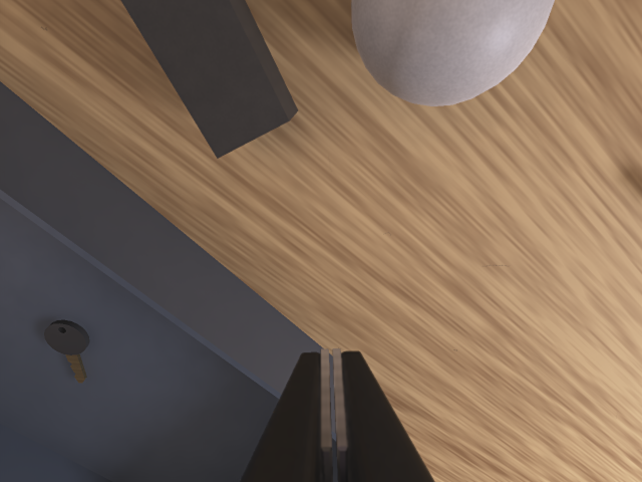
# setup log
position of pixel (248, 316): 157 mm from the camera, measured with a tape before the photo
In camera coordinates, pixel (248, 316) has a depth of 157 mm.
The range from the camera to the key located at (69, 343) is 183 mm.
